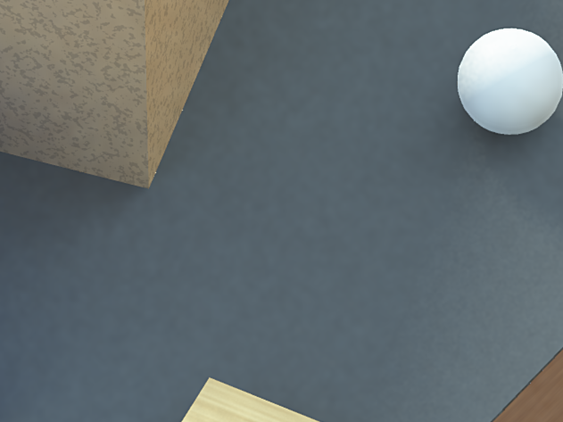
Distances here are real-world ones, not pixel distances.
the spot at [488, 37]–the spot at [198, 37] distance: 12 centimetres
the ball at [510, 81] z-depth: 195 centimetres
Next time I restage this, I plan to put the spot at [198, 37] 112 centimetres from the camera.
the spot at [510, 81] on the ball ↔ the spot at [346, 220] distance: 9 centimetres
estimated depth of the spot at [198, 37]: 198 centimetres
